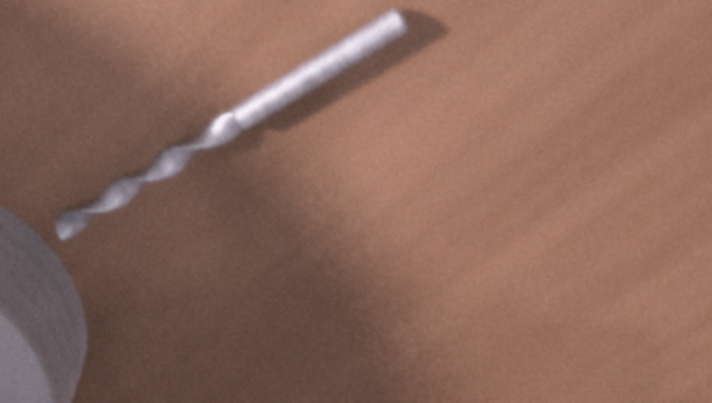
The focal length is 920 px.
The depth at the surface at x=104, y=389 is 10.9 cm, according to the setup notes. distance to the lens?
10.9 cm
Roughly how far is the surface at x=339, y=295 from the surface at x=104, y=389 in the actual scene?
3.1 cm
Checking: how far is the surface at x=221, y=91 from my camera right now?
9.4 cm
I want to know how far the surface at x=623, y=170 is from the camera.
10.1 cm
